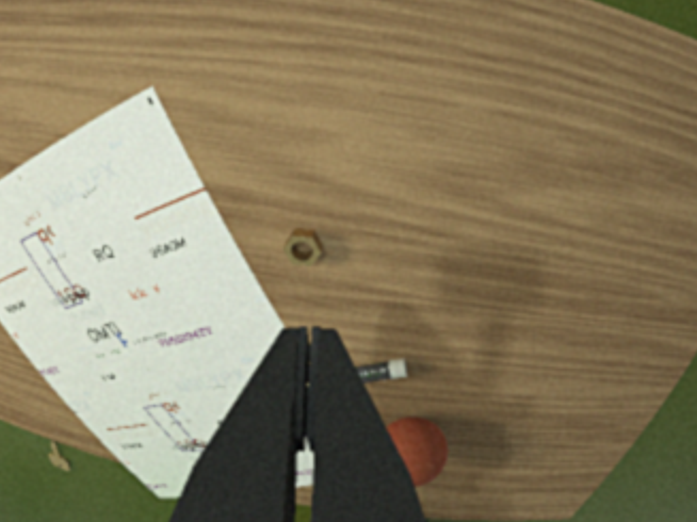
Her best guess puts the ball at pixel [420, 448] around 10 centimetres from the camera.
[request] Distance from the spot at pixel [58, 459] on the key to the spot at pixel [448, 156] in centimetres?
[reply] 43.1 centimeters
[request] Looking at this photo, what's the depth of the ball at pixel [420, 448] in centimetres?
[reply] 26.9 centimeters
